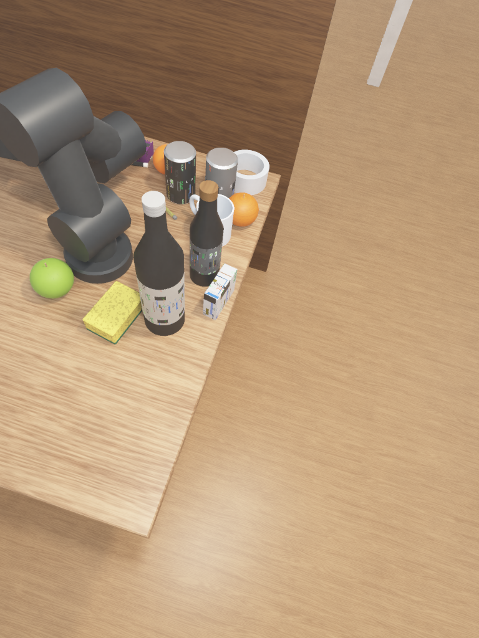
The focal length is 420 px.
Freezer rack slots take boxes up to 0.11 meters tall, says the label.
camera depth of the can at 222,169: 0.862 meters
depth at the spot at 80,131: 0.635 meters
